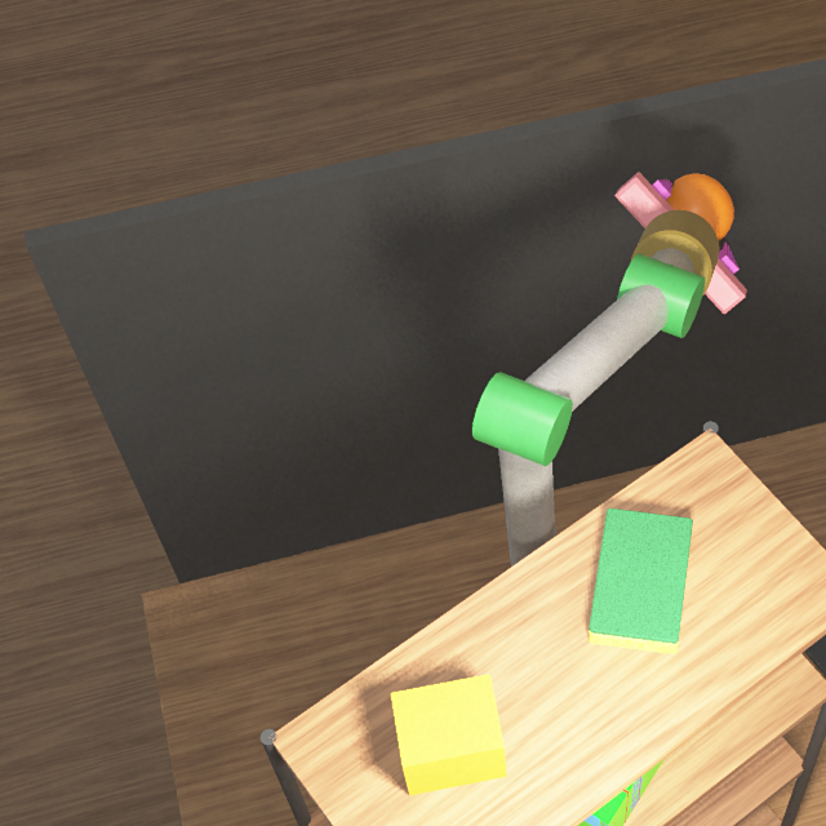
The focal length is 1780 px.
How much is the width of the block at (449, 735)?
Around 0.066 metres across.
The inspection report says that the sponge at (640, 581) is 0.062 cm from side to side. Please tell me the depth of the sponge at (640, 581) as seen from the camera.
Its depth is about 1.27 metres.
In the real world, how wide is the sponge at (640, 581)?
Roughly 0.062 metres. The 0.062 cm figure must have the wrong number or unit.
